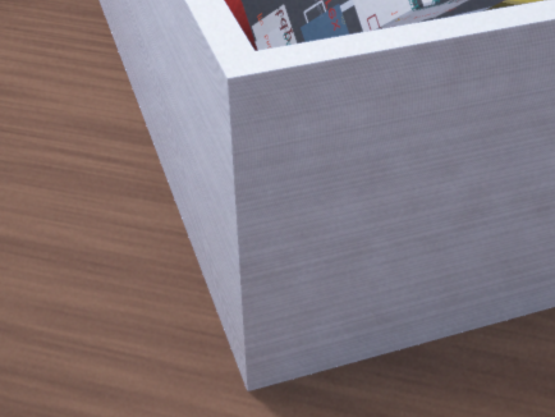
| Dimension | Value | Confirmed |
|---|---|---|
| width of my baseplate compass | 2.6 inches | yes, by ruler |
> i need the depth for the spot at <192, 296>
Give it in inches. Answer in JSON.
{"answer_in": 12.5}
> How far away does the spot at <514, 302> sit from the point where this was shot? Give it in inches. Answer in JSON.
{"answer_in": 11.8}
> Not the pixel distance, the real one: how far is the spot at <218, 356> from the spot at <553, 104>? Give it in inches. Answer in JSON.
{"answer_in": 5.4}
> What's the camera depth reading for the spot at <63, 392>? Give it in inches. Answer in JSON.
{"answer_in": 11.2}
